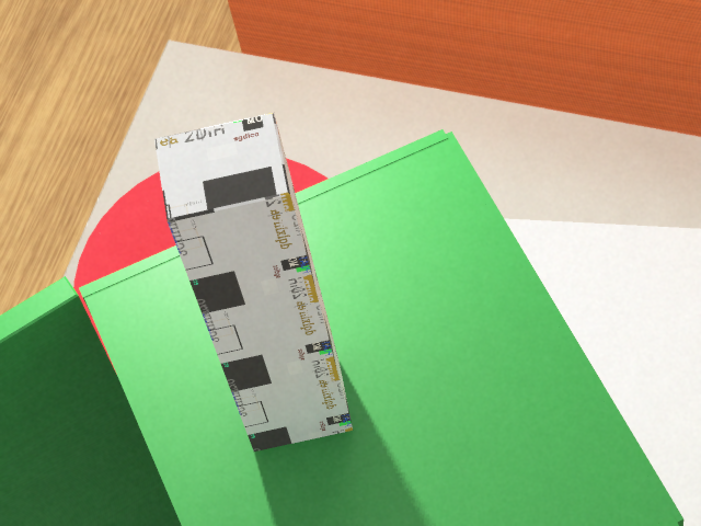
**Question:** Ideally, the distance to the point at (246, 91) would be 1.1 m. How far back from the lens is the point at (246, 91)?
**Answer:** About 1.354 m.

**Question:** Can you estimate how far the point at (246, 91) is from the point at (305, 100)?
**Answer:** About 0.045 m.

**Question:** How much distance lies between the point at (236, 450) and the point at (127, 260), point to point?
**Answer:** About 0.45 m.

